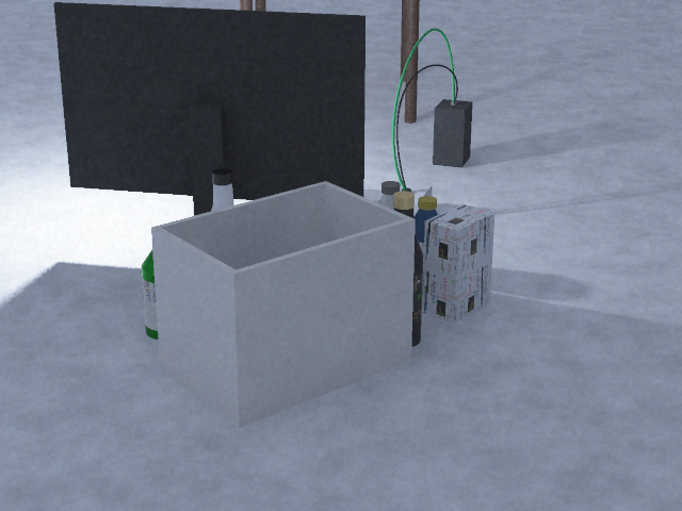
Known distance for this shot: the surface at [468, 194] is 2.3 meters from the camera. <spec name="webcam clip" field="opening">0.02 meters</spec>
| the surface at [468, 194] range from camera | 2.3 meters |
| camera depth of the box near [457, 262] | 1.75 meters |
